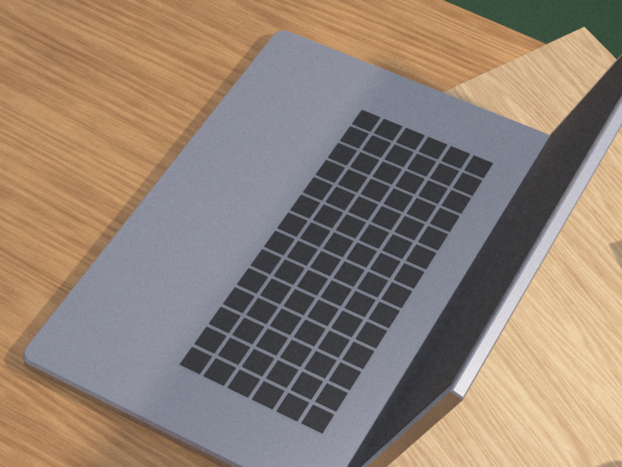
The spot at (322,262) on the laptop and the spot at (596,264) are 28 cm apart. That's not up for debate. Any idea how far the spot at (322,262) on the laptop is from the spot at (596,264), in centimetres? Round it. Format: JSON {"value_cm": 28}
